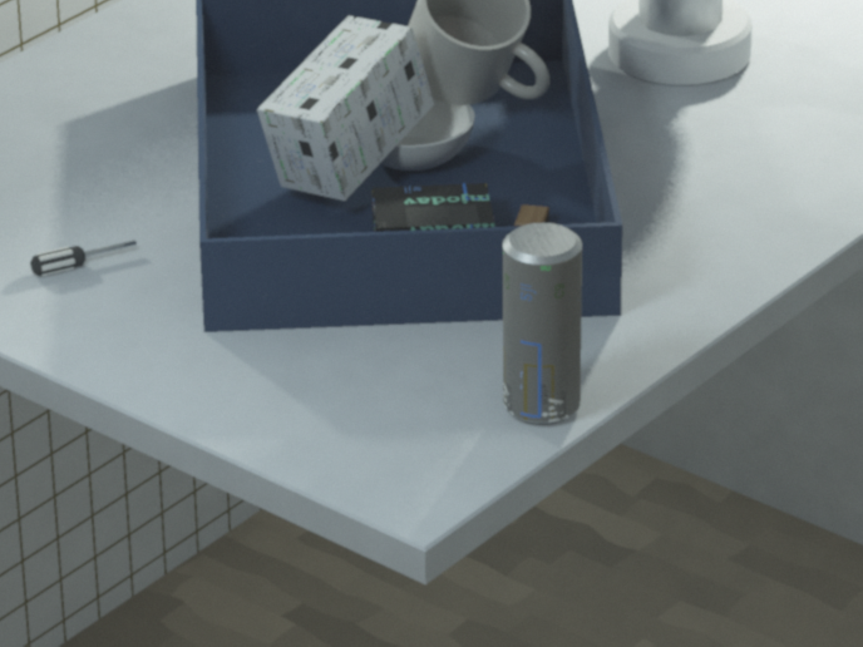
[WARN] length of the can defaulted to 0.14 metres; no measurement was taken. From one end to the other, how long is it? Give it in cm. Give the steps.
Depth ≈ 247.9 cm
Opposite edges: (542, 223), (542, 424)
Apparent size = 424 - 223 = 201 px
Focal length ≈ 3650 px
Real size = depth · apparent size / focal length = 247.9 · 201 / 3650 = 13.7 cm
